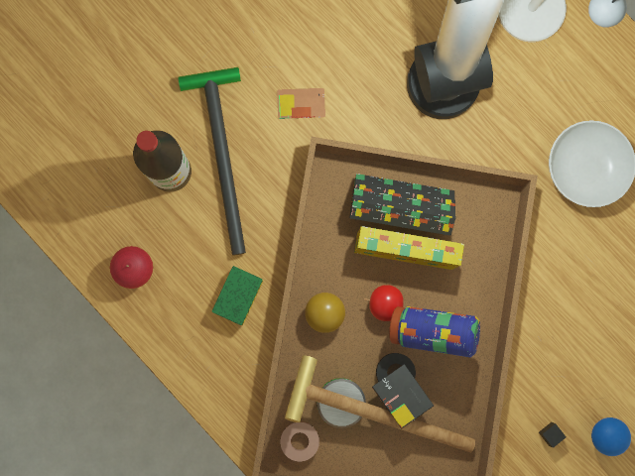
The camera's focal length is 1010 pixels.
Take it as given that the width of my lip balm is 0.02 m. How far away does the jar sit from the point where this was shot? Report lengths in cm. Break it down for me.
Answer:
Actual span ≈ 6.8 cm
Edge pixels: (431, 350), (437, 310)
Span in pixels = sqrt((437 - 431)^2 + (350 - 310)^2) = 40 px
Depth = focal length * actual span / span in pixels = 1010 * 6.8 / 40 = 171.7 cm
